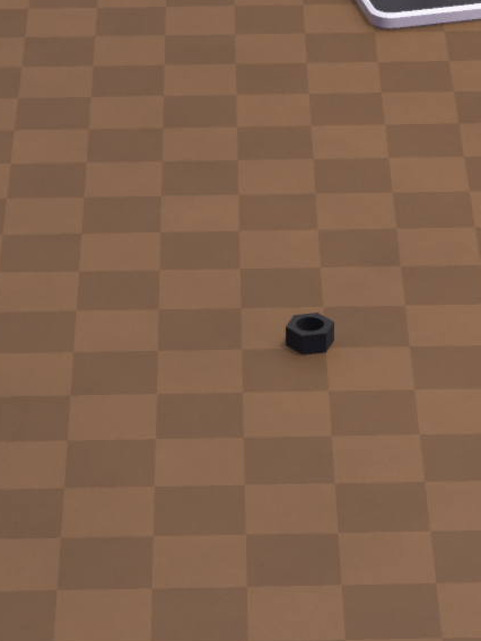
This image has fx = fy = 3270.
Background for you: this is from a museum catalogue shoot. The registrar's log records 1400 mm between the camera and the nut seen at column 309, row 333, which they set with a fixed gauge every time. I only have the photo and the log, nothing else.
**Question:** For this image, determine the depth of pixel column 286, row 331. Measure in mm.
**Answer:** 1406 mm

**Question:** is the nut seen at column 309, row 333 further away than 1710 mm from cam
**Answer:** nope

